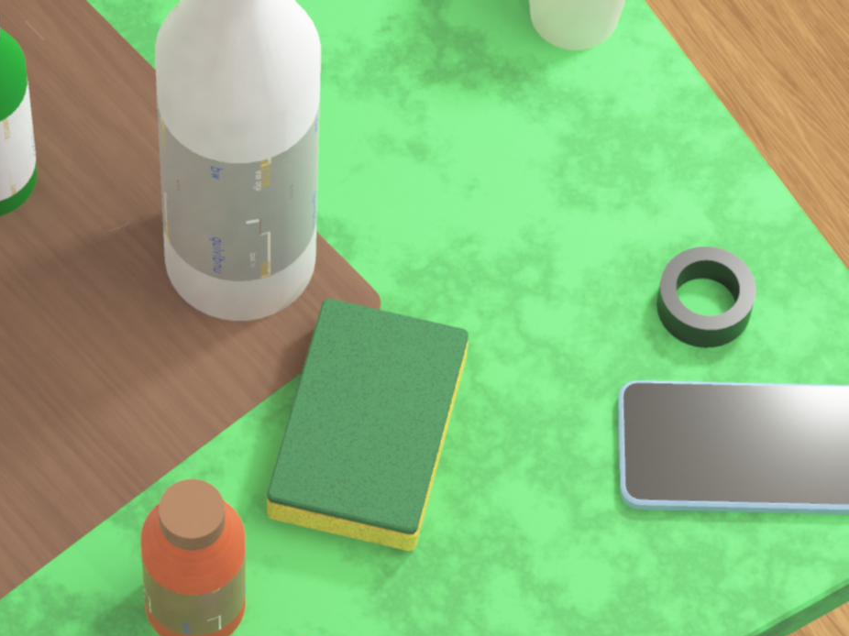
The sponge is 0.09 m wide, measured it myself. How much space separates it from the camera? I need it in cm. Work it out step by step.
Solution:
True size = 9.0 cm, as given
Opposite edges: (292, 403), (443, 443)
Size in the image = sqrt((443 - 292)**2 + (443 - 403)**2) = 156 px
Focal length ~ 3600 px
Depth = focal length * true size / size in the image = 3600 * 9.0 / 156 = 207.7 cm
